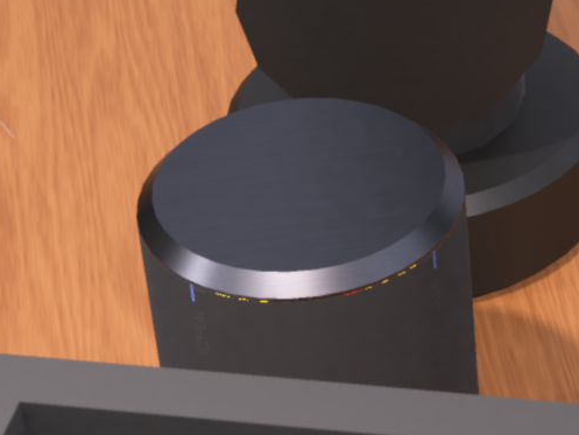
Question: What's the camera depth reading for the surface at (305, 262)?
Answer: 59.2 cm

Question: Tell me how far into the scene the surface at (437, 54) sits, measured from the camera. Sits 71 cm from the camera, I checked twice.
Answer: 71 cm

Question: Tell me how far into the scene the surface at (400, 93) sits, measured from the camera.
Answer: 71.8 cm

